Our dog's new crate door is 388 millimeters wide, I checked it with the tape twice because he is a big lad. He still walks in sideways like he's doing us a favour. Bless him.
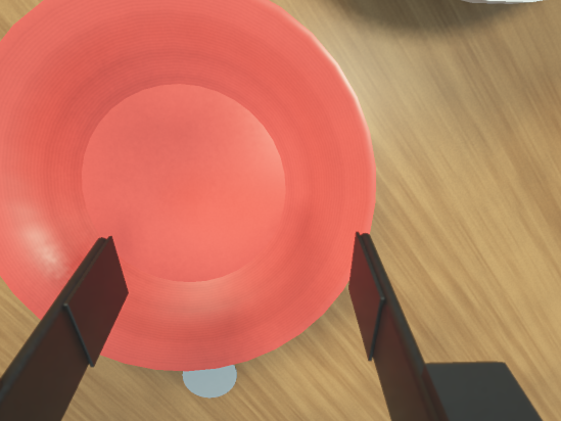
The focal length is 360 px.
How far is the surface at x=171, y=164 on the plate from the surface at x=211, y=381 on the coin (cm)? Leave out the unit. 10.5
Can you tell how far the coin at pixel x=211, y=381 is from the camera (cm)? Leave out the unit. 17.2
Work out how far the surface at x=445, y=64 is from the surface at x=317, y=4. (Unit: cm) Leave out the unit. 5.5
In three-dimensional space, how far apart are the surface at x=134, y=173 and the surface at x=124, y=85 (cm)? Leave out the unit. 3.3
